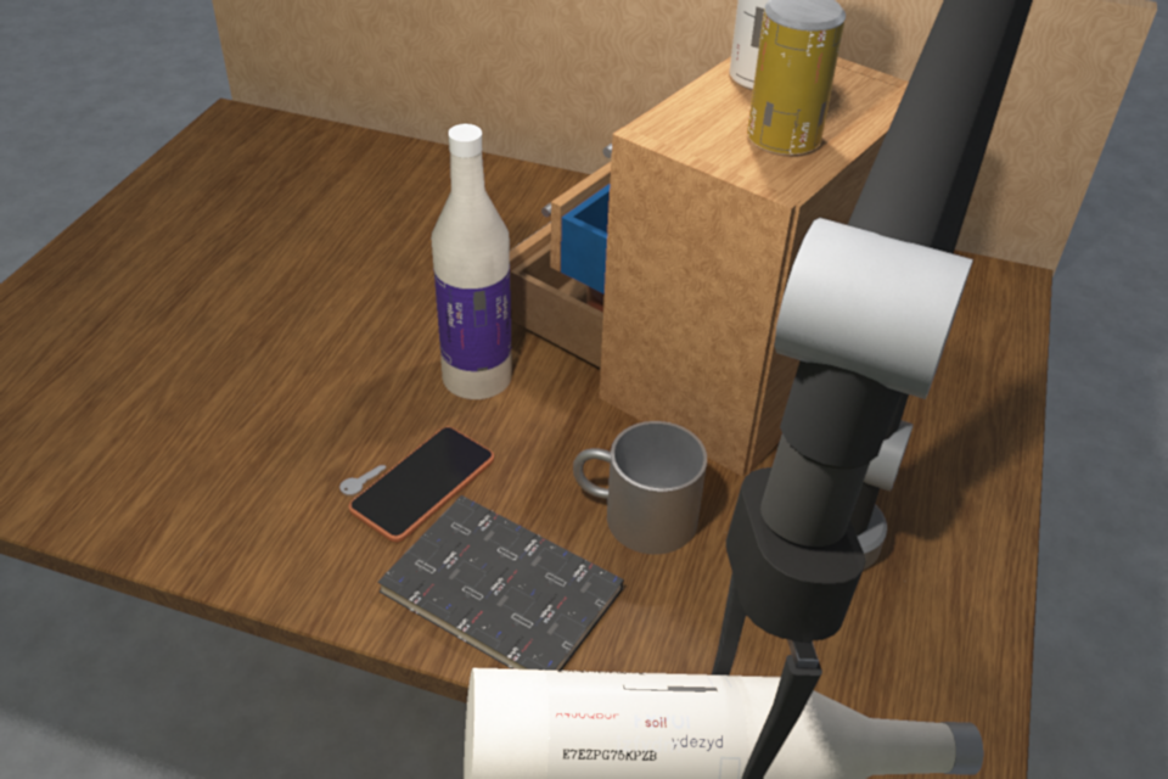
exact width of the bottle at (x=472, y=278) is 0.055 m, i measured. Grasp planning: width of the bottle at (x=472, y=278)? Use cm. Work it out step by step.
Physical size ≈ 5.5 cm (from the question)
So the width is 5.5 cm.
